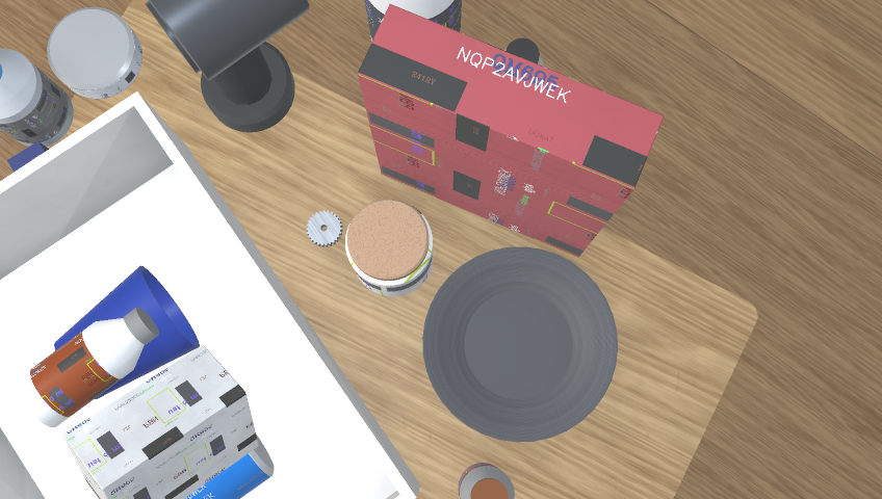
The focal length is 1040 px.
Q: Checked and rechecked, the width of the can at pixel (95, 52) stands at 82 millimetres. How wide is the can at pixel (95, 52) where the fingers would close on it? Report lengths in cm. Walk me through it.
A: Real size = 8.2 cm (given)
There's nothing to calculate: the width is 8.2 cm.
